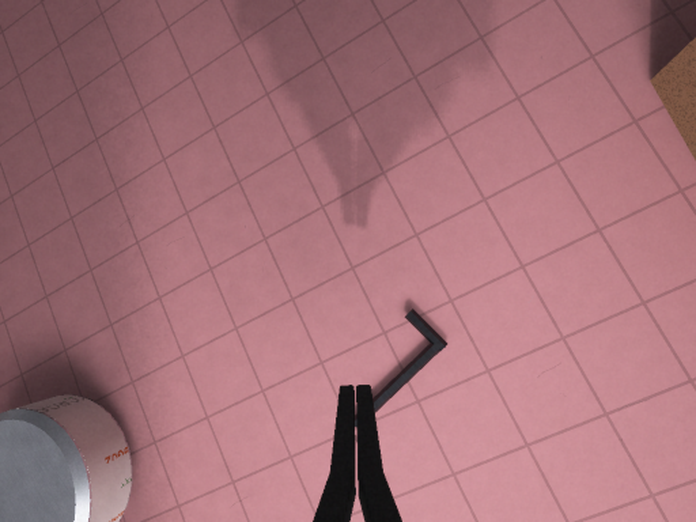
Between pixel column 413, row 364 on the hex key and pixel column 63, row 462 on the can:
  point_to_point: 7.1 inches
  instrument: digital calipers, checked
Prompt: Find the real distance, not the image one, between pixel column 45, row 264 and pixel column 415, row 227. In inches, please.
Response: ~9.2 inches.

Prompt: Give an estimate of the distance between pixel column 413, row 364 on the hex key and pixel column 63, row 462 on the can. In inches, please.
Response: 7.1 inches.

